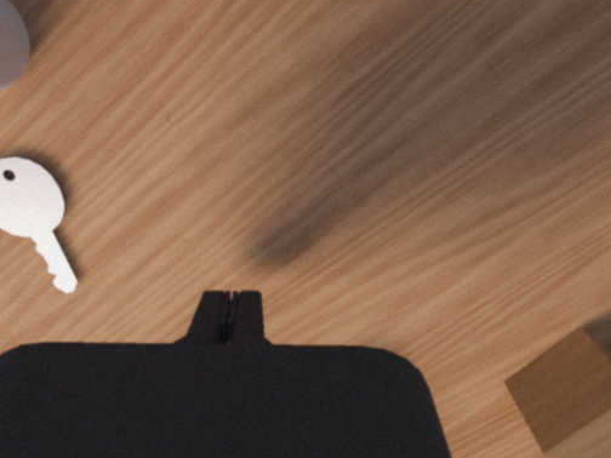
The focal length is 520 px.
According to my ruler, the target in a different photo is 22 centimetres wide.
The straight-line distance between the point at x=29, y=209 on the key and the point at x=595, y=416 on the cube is 19.1 centimetres.
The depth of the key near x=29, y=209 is 16.3 centimetres.
